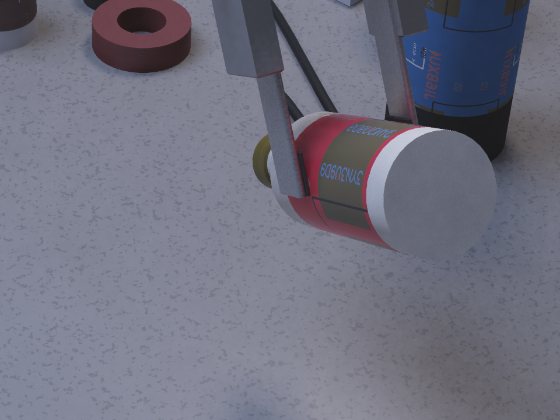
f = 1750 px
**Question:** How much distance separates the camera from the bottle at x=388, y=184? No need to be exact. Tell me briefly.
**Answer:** Close to 0.74 meters.

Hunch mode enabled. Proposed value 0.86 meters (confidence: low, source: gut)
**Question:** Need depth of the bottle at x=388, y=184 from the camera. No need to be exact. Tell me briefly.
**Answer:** Close to 0.74 meters.

